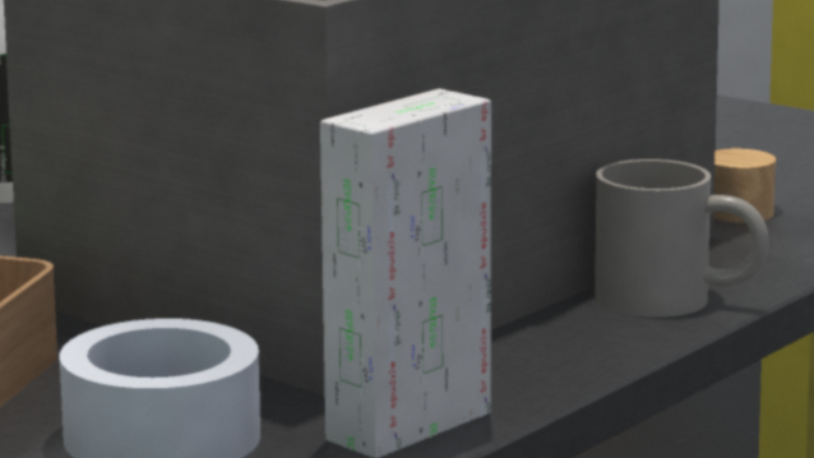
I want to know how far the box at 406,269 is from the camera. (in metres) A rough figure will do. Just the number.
1.2
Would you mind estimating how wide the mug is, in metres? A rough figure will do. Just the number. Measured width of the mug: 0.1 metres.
0.1
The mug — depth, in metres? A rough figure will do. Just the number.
1.4
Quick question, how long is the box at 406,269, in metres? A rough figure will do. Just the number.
0.2
